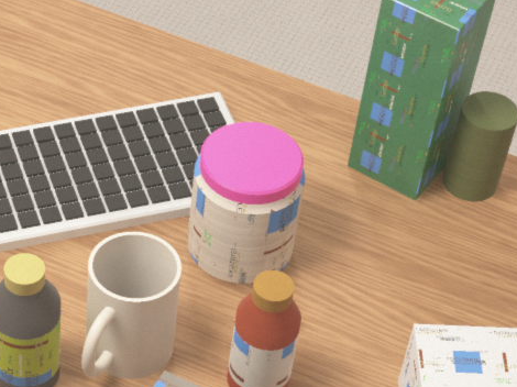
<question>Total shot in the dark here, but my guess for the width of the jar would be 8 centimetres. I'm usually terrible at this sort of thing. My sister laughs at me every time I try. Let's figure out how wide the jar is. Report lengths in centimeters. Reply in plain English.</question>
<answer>Measured across, the jar comes to 8.7 centimetres.</answer>
